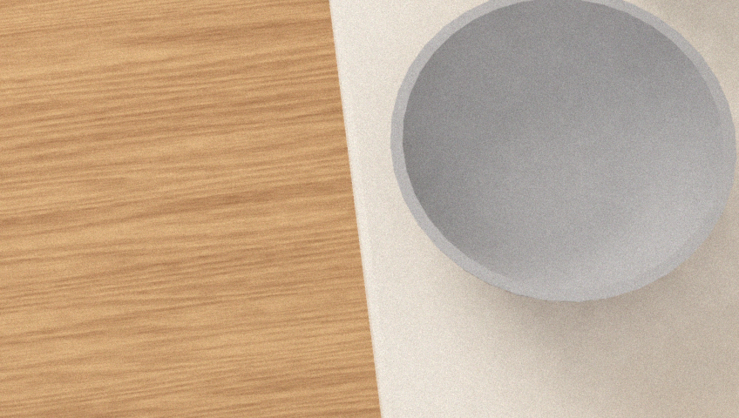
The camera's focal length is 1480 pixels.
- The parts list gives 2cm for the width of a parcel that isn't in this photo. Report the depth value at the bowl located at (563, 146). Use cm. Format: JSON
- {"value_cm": 37.9}
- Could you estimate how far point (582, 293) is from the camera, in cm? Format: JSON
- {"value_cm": 34.1}
